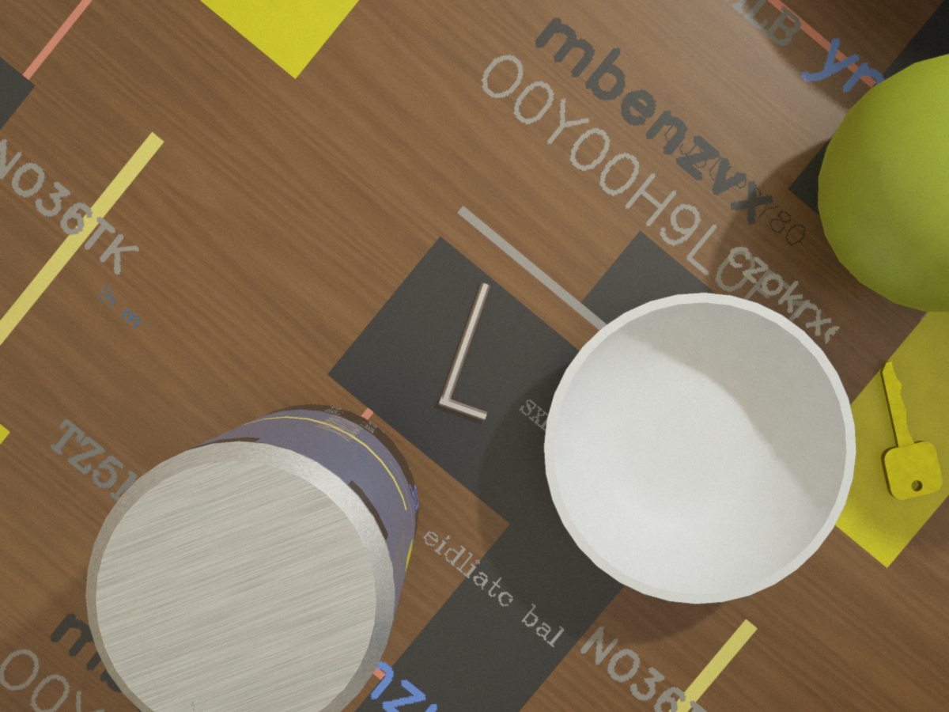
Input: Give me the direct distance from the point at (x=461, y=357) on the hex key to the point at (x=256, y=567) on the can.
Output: They're about 125 mm apart.
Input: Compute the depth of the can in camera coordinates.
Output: Its depth is about 219 mm.
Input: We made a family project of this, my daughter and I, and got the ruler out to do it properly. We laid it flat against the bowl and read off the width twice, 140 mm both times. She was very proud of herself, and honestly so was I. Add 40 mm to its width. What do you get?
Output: That would be 180 mm.
